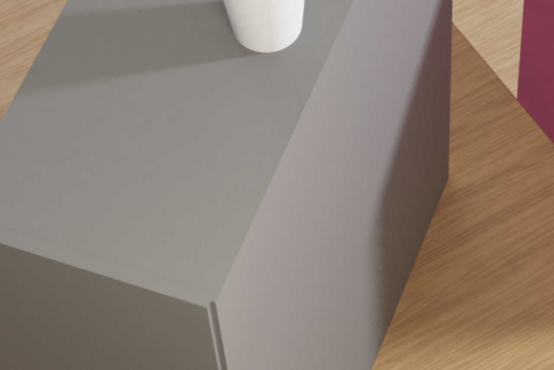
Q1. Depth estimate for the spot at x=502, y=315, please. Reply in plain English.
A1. That's 6 ft.

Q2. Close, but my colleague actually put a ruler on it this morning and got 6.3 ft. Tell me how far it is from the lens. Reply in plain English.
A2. That's 6.3 ft.

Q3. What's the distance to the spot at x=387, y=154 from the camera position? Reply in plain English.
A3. The depth is 5.5 ft.

